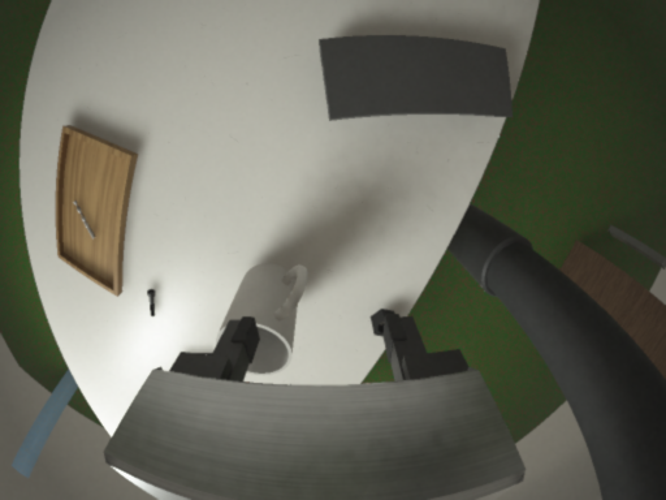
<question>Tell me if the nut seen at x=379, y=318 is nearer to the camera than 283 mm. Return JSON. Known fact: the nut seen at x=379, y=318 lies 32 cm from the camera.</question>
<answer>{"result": false}</answer>
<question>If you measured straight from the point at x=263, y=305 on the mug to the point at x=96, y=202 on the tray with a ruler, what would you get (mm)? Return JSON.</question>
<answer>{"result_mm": 273}</answer>
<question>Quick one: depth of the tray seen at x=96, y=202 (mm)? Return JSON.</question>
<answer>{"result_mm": 247}</answer>
